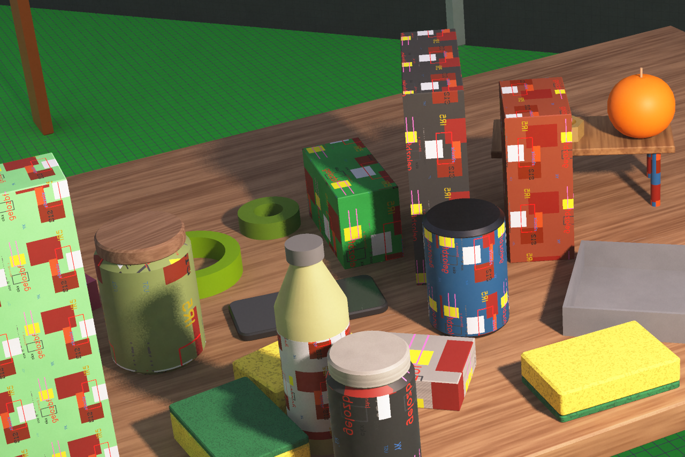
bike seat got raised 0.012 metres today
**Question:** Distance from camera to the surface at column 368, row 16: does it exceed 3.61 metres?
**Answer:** yep

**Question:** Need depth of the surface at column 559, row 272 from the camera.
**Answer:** around 1.44 metres

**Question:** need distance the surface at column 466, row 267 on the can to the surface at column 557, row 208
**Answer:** around 0.17 metres

